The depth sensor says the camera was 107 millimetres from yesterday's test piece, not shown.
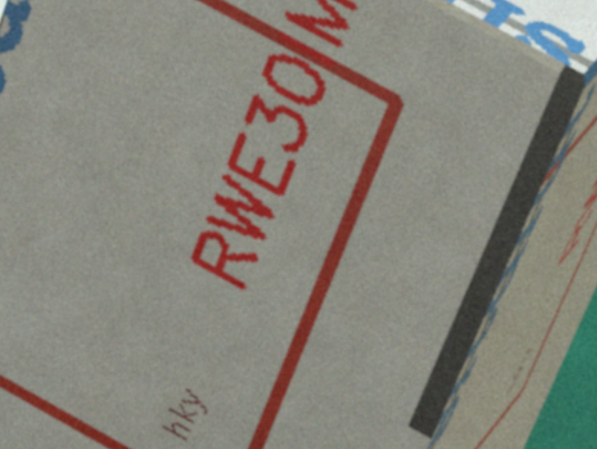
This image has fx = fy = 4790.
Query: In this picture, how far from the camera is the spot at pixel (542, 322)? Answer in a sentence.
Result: The spot at pixel (542, 322) has a depth from the camera of 572 millimetres.
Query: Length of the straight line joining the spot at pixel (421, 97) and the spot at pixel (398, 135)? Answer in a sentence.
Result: The straight-line distance between the spot at pixel (421, 97) and the spot at pixel (398, 135) is 6 millimetres.
